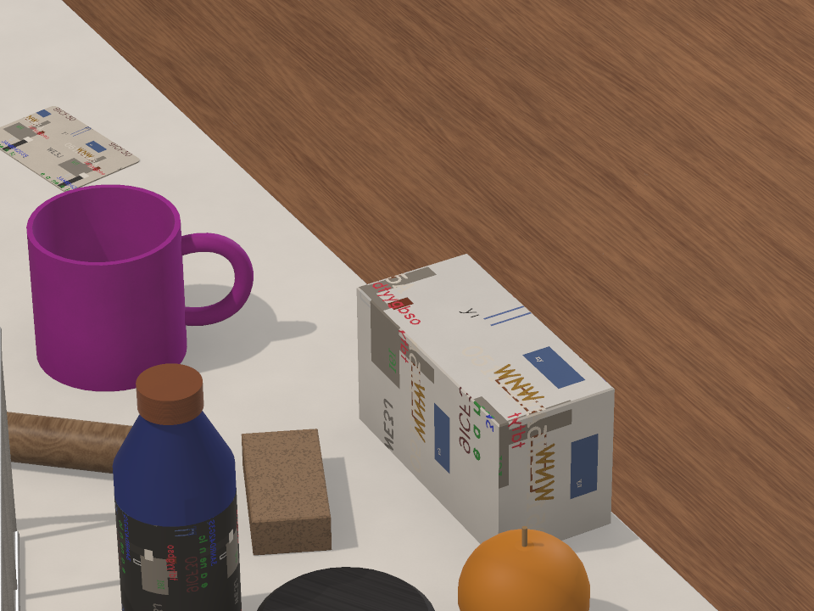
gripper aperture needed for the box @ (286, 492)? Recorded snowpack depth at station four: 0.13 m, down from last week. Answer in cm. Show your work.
Depth ~ 170.7 cm
Opposite edges: (247, 496), (326, 487)
Span in the image = sqrt((326 - 247)**2 + (496 - 487)**2) = 80 px
Focal length ~ 3500 px
True span = depth * span in the image / focal length = 170.7 * 80 / 3500 = 3.9 cm
